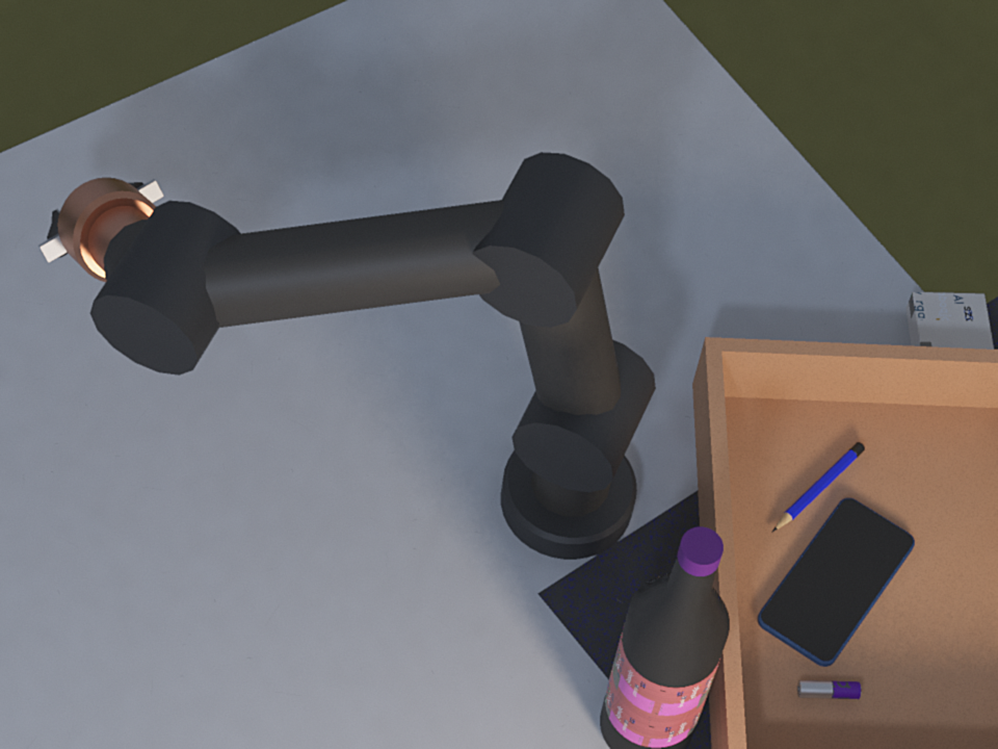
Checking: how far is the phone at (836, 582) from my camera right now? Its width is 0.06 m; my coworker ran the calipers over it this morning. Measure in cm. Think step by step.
True span = 6.0 cm (from the question)
Edge pixels: (800, 556), (873, 607)
Span in pixels = sqrt((873 - 800)^2 + (607 - 556)^2) = 89 px
Focal length: about 2240 px
Depth = focal length * true span / span in pixels = 2240 * 6.0 / 89 = 151.0 cm
